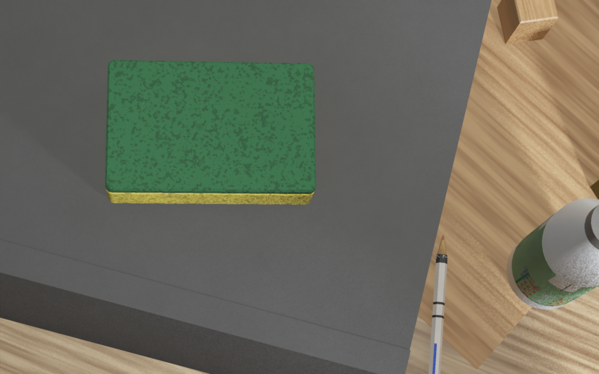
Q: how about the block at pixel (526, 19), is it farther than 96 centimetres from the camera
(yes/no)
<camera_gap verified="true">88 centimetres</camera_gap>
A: No
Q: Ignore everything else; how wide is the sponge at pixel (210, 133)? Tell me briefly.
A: 7.1 centimetres wide.
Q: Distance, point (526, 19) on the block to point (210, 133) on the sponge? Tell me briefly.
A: I get 31.9 centimetres.
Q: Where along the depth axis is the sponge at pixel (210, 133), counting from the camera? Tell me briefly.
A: 64.4 centimetres from the camera.
